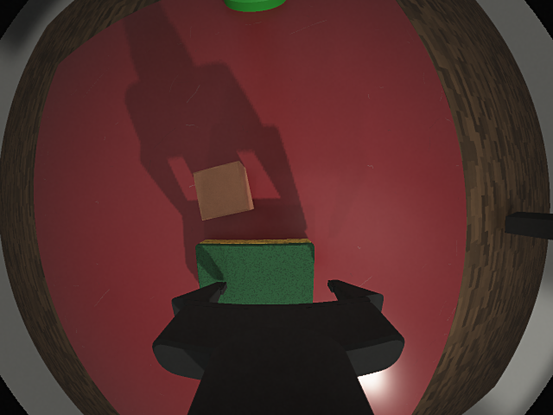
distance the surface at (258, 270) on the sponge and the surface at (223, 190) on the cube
0.069 metres
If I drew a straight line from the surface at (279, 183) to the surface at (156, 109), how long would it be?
0.16 metres
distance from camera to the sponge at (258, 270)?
0.157 metres
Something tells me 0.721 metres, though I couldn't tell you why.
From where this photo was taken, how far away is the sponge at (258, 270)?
0.157 metres
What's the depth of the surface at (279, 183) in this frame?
0.179 metres
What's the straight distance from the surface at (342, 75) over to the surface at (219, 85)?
0.131 metres
